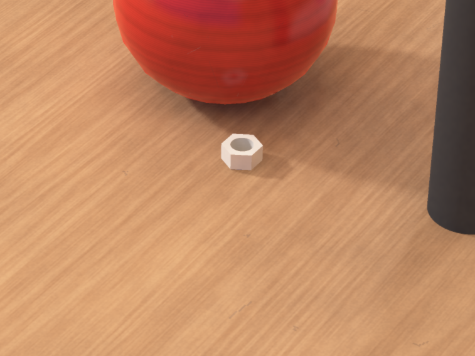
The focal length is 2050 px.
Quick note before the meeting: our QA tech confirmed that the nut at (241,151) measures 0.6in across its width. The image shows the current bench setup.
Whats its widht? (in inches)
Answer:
The answer is 0.6in.
